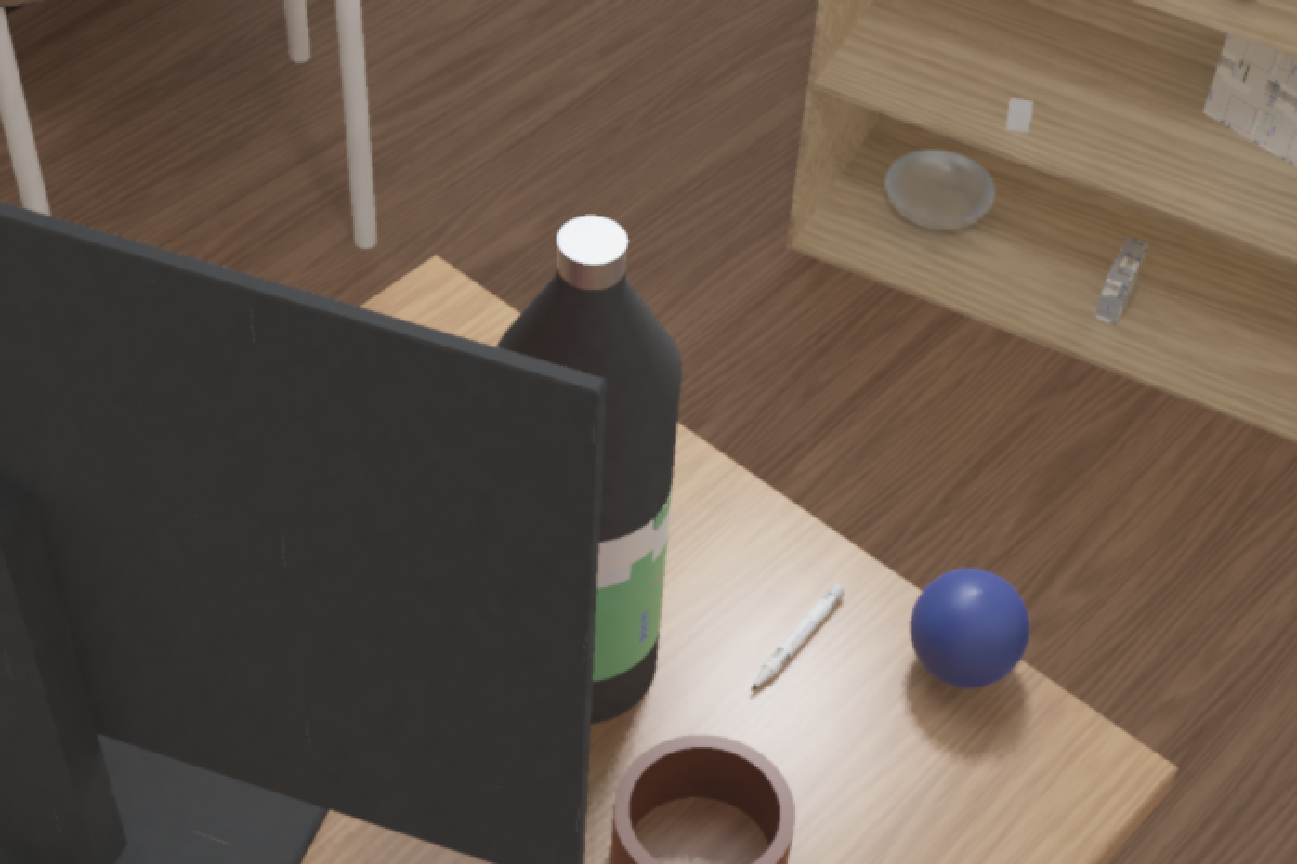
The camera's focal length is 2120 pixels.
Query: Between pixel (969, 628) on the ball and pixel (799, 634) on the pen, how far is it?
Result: Around 4 inches.
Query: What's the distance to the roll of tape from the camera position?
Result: Estimated at 43.5 inches.
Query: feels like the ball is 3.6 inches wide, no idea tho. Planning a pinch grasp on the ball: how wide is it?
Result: 2.5 inches
